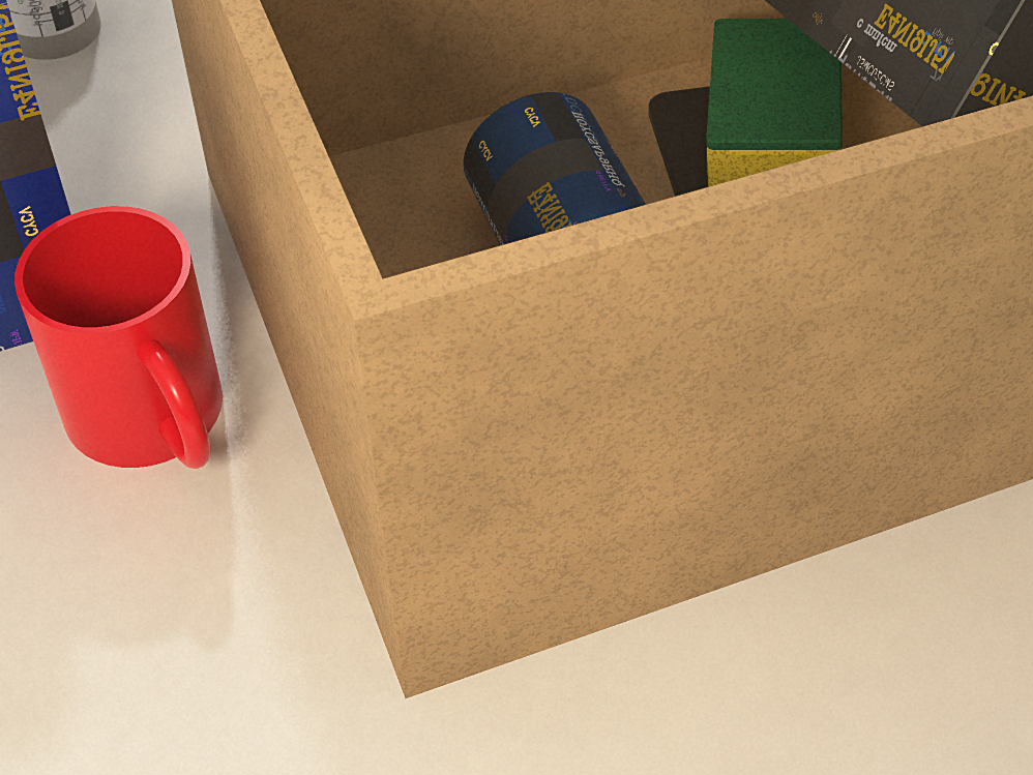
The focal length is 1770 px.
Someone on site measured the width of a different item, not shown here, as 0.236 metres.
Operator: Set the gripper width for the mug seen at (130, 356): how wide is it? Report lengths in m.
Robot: 0.065 metres.
